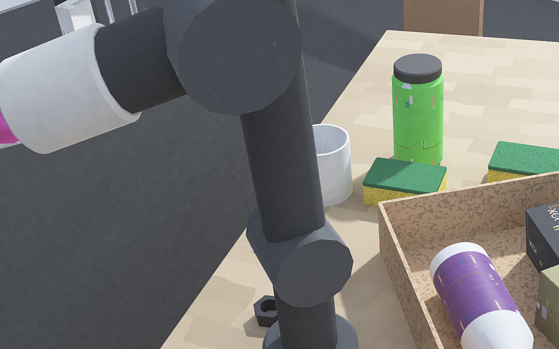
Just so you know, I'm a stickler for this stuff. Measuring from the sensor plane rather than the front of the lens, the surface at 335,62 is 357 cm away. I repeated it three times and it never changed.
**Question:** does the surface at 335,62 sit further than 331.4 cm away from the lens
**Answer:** Yep

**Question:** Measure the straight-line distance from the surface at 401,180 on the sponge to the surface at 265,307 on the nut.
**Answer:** 28.2 cm

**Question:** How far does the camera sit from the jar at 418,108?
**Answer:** 108.8 cm

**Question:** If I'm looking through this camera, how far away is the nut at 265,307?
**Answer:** 93.9 cm

